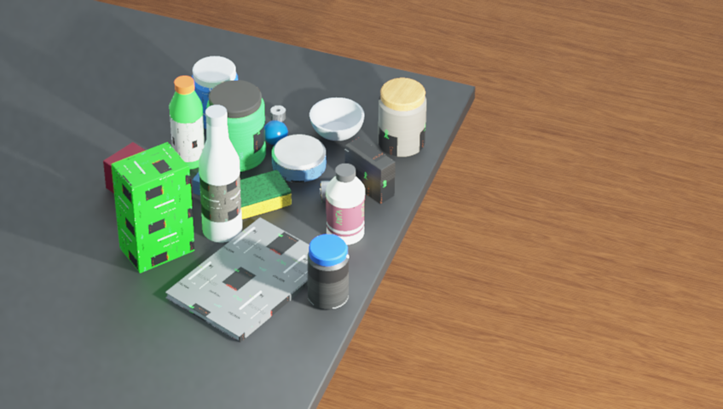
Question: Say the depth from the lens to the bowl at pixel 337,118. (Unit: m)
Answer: 3.22 metres from the camera.

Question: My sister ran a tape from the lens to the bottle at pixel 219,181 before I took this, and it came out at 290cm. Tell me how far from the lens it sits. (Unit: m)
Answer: According to the information above, 2.9 metres.

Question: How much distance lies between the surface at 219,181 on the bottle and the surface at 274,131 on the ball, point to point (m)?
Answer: Straight line: 0.25 metres.

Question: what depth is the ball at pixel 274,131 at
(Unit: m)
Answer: That's 3.13 metres.

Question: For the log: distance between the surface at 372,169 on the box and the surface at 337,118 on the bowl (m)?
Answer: 0.2 metres

